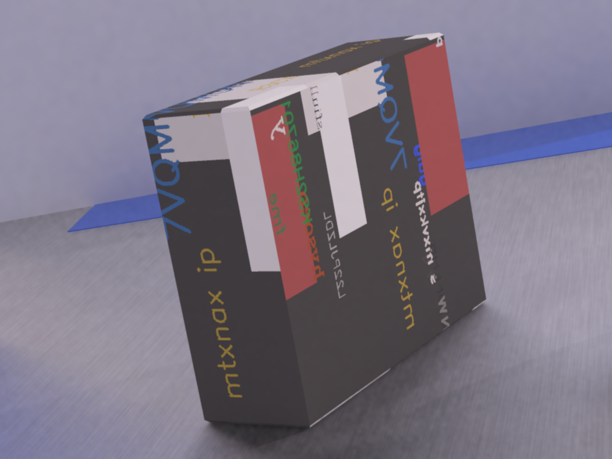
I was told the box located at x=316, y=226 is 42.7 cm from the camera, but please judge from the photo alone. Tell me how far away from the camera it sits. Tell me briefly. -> About 35 cm from the camera.
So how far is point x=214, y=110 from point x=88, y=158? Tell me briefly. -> That's roughly 32.5 cm.
